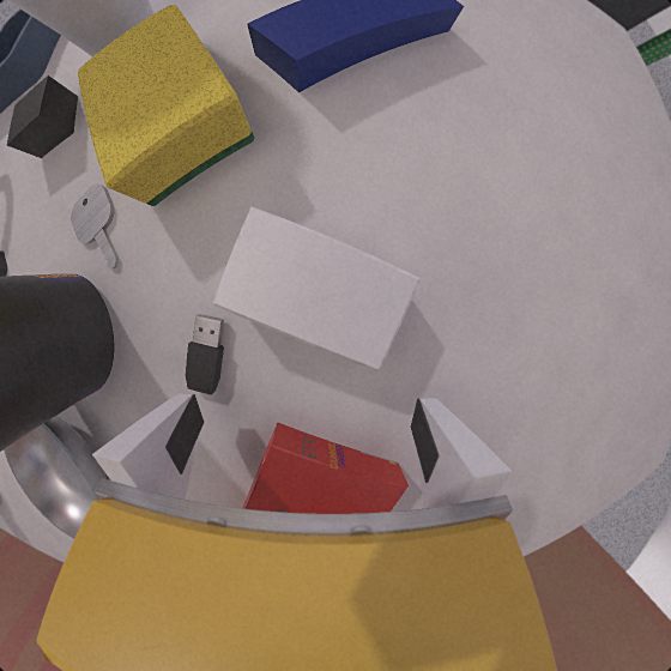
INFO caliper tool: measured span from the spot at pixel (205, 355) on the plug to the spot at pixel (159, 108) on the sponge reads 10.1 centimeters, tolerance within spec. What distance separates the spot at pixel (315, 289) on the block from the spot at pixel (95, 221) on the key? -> It comes to 12.1 centimeters.
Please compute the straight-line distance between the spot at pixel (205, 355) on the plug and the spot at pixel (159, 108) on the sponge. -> It comes to 10.1 centimeters.
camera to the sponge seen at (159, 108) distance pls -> The camera is 6.9 centimeters from the sponge seen at (159, 108).
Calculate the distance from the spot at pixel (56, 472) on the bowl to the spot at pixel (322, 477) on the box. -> I get 19.8 centimeters.
